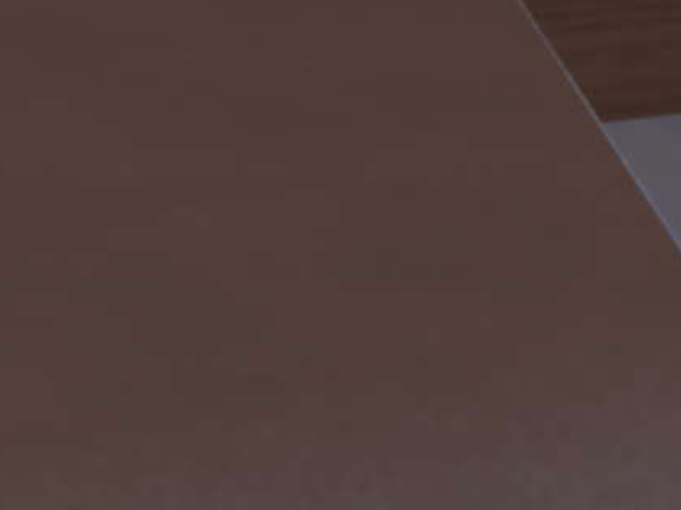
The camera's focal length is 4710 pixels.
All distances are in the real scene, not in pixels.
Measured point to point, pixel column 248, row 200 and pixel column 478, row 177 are 7 cm apart.
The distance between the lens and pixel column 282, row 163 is 128 cm.
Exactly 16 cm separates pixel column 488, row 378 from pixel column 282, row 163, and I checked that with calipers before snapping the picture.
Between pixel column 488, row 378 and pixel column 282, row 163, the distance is 16 cm.
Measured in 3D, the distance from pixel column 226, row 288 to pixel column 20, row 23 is 22 cm.
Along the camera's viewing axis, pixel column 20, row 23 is 136 cm out.
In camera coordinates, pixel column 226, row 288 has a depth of 116 cm.
